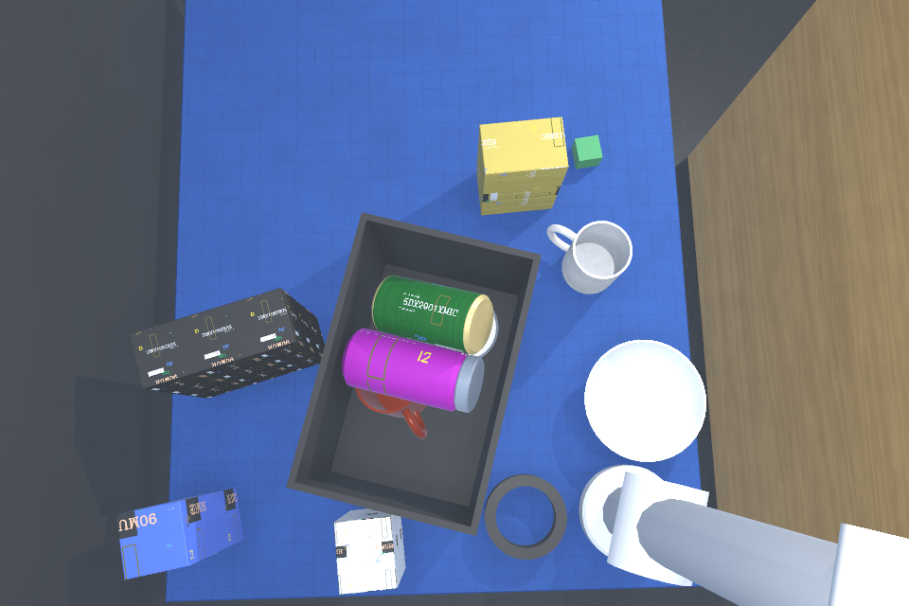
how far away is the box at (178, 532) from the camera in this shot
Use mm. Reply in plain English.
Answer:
Approximately 793 mm.
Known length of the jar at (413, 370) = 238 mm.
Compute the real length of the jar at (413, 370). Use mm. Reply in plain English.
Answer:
It's 238 mm long.
